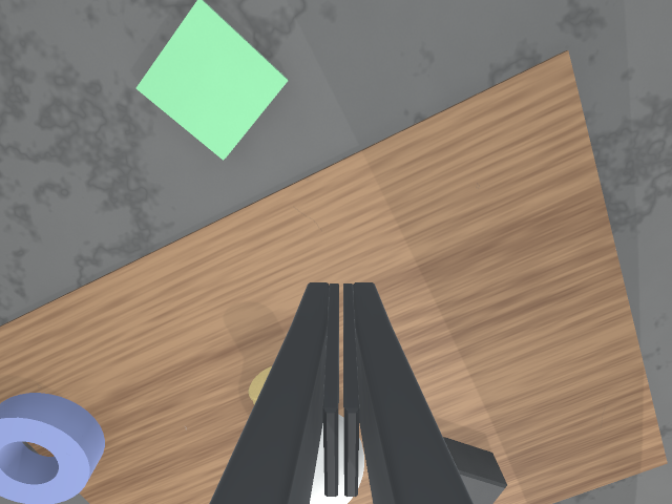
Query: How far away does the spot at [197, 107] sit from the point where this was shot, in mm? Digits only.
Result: 187
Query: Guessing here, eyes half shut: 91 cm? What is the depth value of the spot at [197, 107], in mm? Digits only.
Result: 187
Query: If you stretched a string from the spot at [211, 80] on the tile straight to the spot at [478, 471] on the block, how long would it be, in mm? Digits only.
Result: 250
